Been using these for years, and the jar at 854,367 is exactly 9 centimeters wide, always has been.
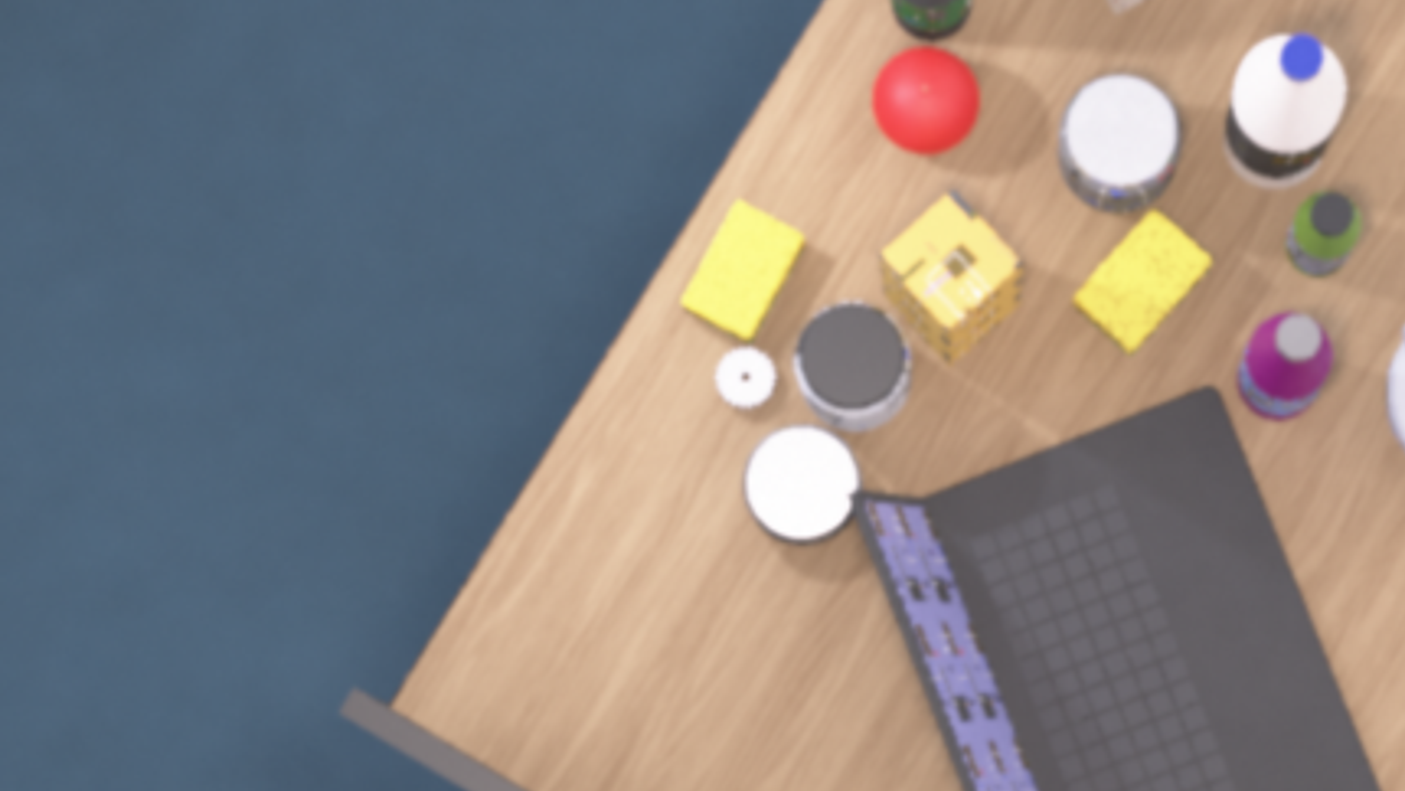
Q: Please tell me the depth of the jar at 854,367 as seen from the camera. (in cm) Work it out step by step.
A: Actual span ≈ 9.0 cm (given)
Edges: (795, 366), (909, 366)
Apparent span = 909 - 795 = 114 px
Focal length ≈ 4690 px
Distance = focal length · actual span / apparent span = 4690 · 9.0 / 114 = 370.3 cm
